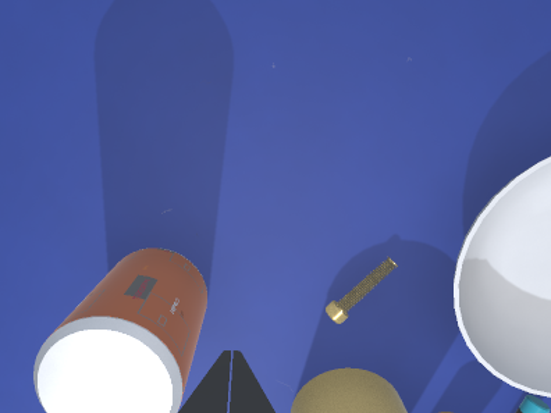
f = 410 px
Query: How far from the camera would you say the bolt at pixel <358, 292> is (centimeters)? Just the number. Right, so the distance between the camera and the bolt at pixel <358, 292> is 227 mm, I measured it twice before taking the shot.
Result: 22.7
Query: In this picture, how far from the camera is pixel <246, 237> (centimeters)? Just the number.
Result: 22.7
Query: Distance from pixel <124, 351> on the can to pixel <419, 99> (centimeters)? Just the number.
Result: 18
